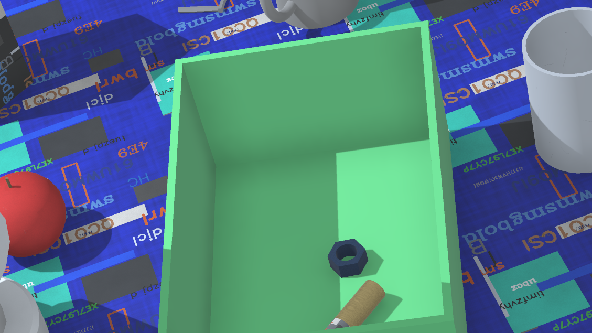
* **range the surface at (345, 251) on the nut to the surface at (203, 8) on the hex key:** 0.35 m.
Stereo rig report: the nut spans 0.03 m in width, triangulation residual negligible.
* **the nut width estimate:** 0.03 m.
